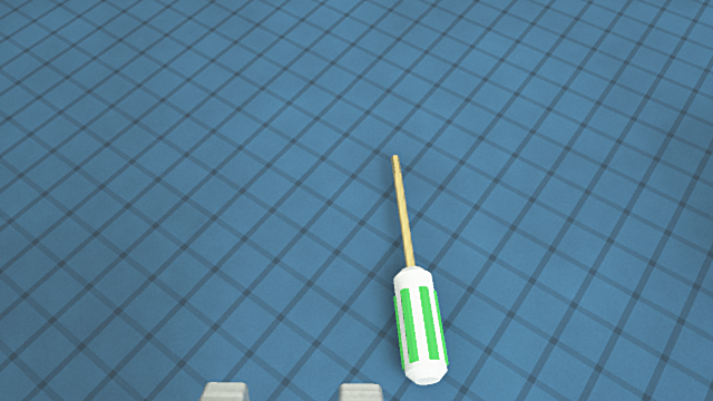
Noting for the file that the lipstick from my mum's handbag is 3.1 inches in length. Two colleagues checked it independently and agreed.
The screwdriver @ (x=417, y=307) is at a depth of 8.1 inches.
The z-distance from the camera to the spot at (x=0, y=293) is 9 inches.
